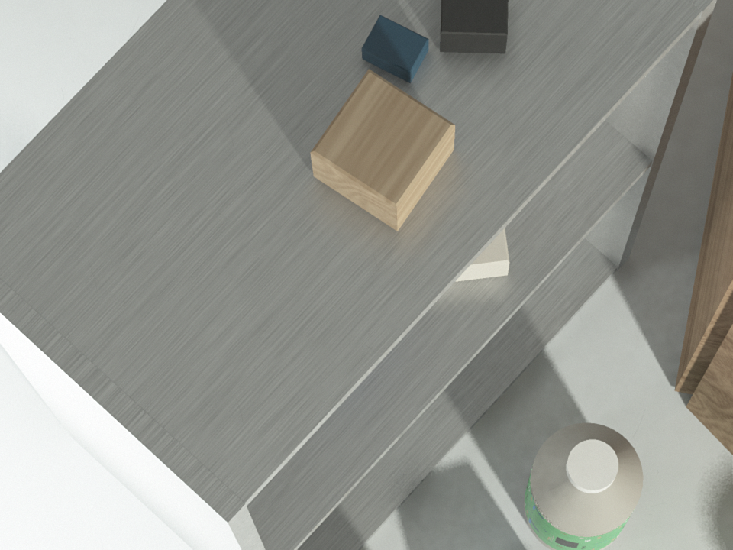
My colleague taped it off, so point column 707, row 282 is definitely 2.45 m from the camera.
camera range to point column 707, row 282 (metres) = 2.45
